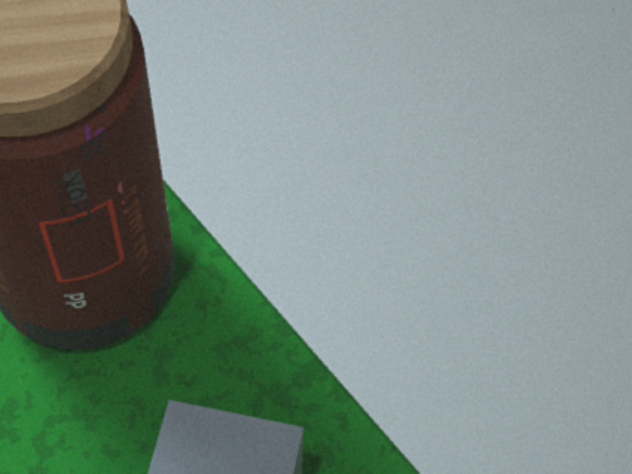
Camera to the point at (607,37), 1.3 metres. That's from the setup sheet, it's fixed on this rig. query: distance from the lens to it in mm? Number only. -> 1300
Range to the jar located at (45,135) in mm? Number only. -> 319
